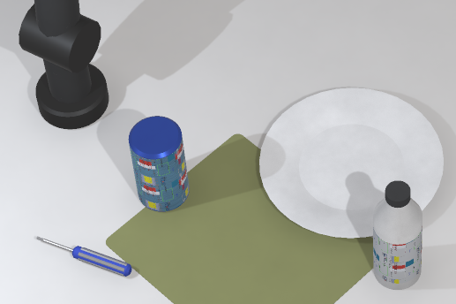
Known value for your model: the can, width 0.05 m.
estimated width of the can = 0.05 m
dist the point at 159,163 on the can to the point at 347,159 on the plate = 0.21 m
